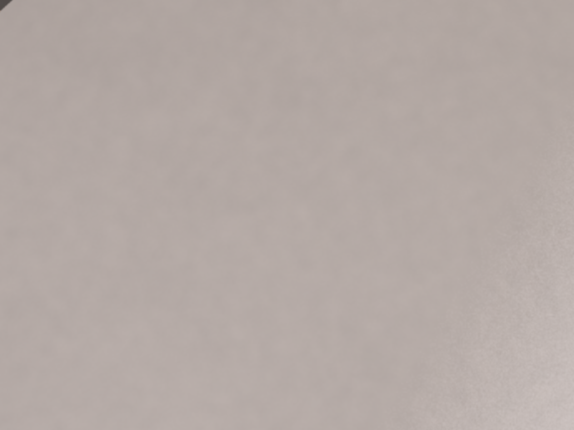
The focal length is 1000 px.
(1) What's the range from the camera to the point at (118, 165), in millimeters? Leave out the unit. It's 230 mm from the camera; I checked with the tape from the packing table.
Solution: 230
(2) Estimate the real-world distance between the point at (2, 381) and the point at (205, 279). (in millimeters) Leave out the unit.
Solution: 45
